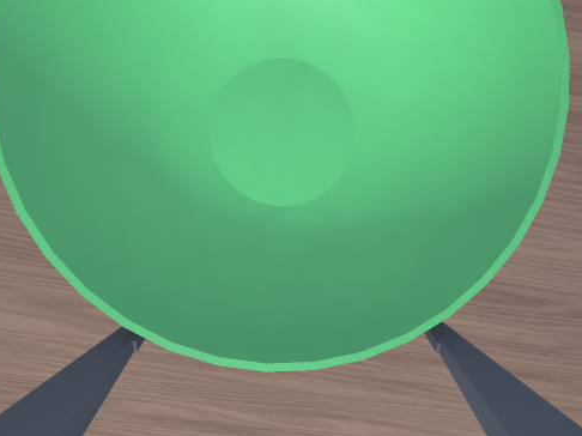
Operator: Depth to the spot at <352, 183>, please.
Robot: About 200 millimetres
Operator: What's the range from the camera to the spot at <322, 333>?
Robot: About 145 millimetres
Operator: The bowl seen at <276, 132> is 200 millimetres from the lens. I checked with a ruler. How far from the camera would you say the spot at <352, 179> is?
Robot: About 200 millimetres
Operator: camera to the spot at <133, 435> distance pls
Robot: About 204 millimetres
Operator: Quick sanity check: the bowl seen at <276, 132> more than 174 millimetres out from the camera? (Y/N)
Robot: Y
